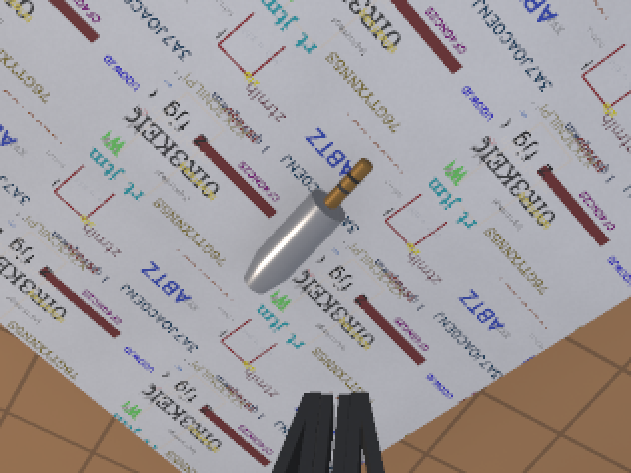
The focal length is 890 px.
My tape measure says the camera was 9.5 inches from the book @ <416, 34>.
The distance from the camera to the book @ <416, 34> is 9.5 inches.
